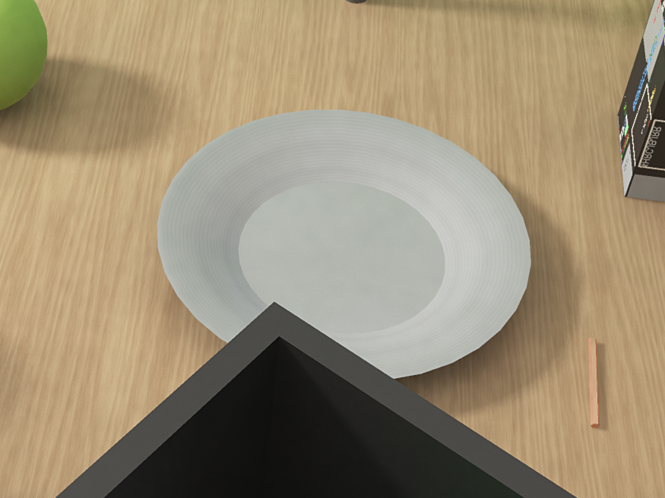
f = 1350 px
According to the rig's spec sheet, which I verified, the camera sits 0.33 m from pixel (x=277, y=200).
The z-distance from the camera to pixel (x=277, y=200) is 0.33 m.
